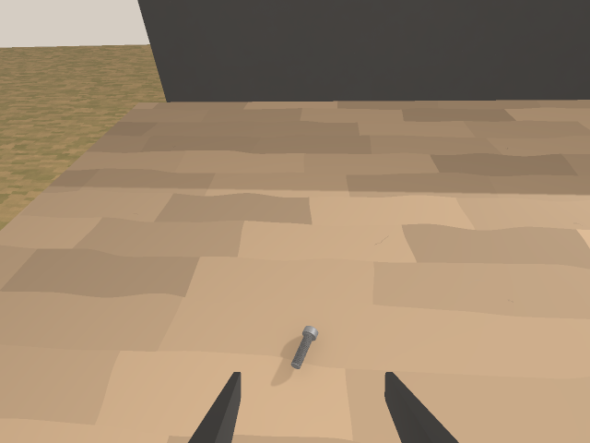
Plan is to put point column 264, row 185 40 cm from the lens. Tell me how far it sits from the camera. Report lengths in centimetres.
34.7 cm.
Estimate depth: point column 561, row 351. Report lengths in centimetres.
20.4 cm.
